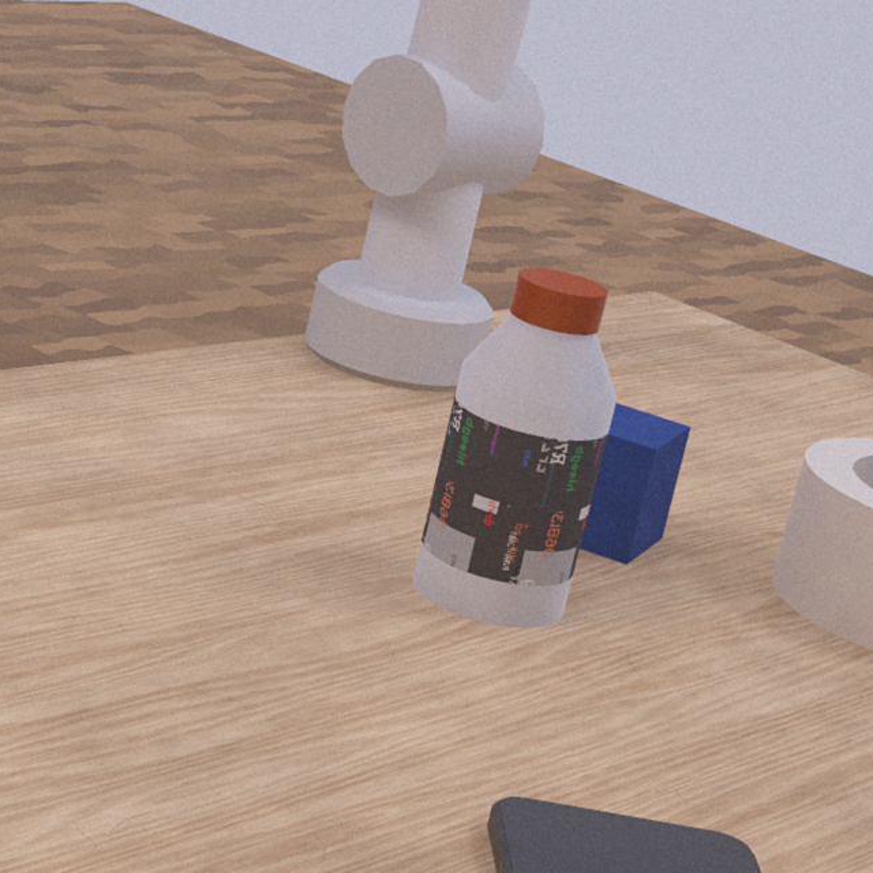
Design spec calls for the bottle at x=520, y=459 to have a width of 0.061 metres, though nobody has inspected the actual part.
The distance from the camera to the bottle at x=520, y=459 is 0.952 metres.
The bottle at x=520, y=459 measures 0.051 metres across.
